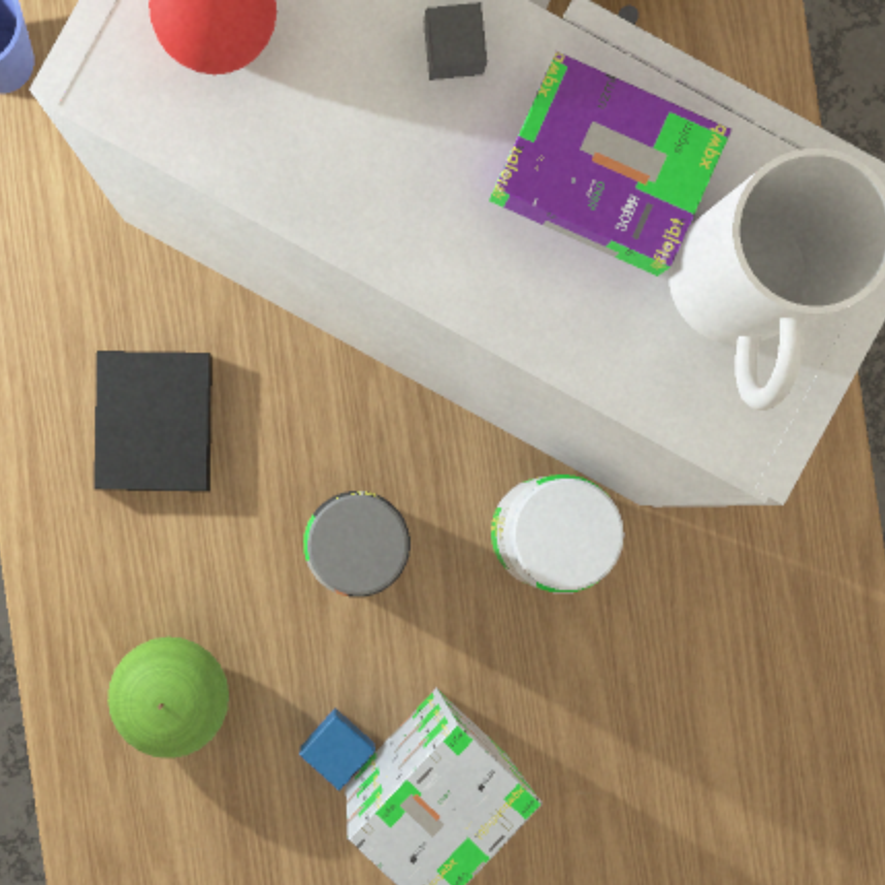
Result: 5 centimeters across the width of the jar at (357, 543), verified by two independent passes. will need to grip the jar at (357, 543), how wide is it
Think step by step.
Physical span = 5.0 cm (given)
Answer: 5.0 cm
